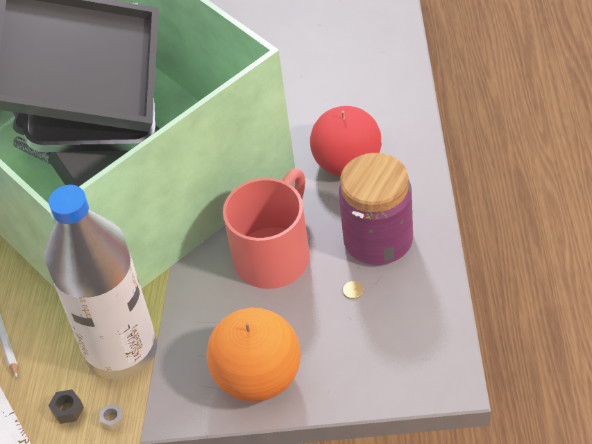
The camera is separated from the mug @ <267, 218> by 127.6 cm.
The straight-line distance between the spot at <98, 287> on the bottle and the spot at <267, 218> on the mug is 24 cm.
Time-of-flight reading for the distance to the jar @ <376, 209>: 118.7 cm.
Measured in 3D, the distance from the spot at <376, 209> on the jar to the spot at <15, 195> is 32.3 cm.
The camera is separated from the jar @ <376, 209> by 118.7 cm.
